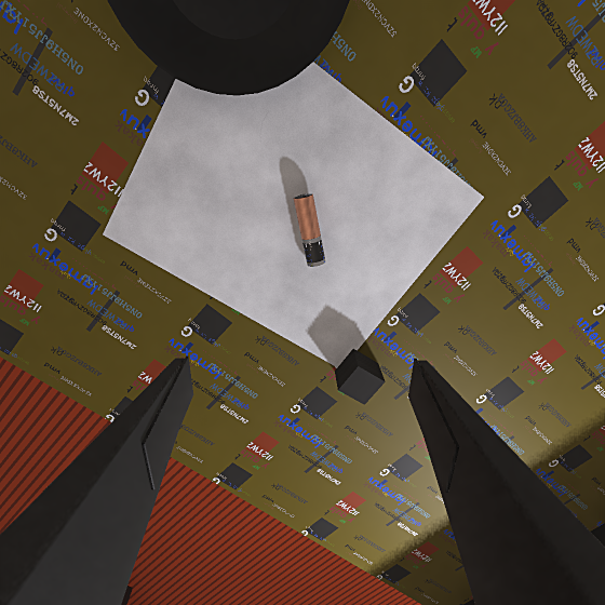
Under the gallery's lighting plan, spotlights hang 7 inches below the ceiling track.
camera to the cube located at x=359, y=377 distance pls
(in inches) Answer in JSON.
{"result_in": 15.5}
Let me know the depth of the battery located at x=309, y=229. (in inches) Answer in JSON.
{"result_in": 13.7}
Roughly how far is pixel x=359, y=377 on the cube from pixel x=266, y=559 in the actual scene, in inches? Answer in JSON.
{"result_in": 58.1}
